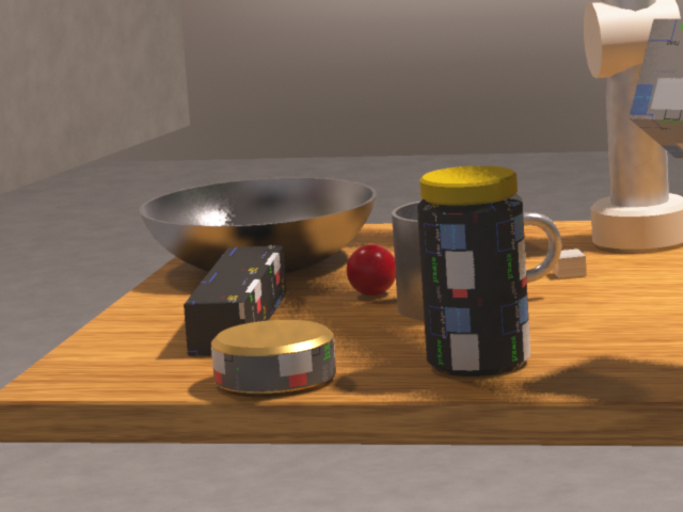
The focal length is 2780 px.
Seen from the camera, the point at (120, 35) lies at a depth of 713 centimeters.
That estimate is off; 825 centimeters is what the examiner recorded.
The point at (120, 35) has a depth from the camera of 825 centimeters.
